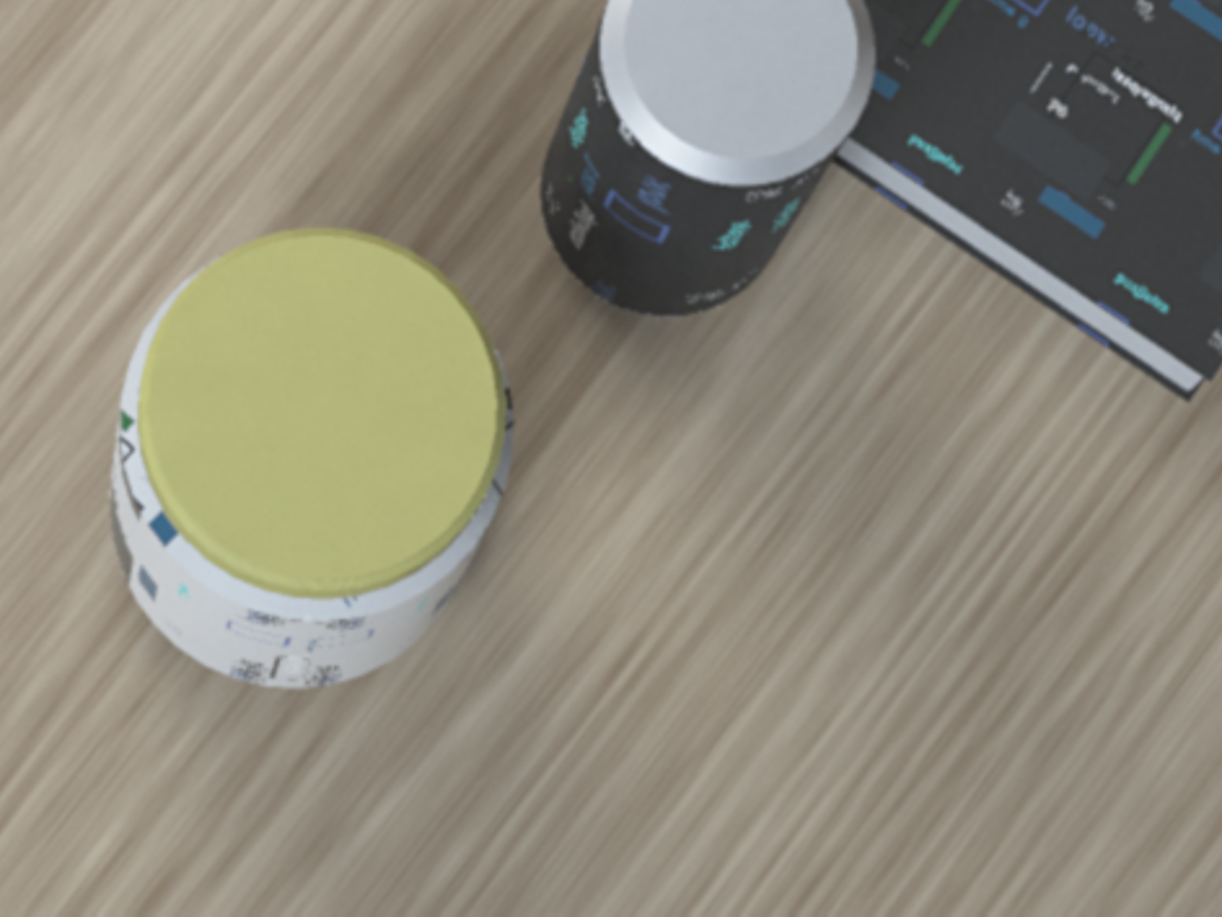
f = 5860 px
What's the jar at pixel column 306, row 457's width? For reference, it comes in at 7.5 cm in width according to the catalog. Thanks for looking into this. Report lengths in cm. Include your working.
True size = 7.5 cm, as given
So the width is 7.5 cm.
